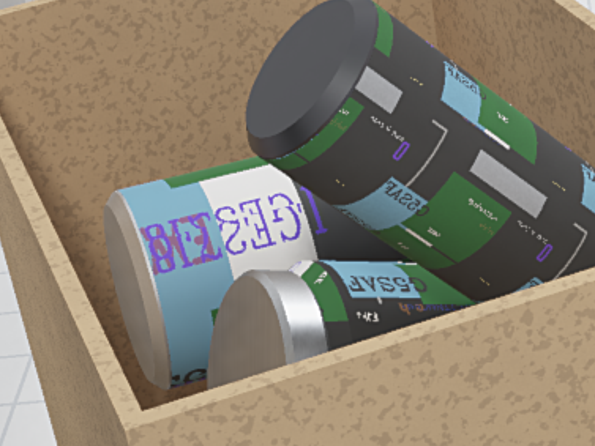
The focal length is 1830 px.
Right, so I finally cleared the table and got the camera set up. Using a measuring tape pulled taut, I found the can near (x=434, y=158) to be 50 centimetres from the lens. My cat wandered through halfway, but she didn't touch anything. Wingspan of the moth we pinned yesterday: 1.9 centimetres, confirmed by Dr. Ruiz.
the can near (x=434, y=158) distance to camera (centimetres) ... 50
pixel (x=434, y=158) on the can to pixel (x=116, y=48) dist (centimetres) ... 25.2
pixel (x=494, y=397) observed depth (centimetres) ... 47.5
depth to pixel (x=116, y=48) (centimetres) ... 72.1
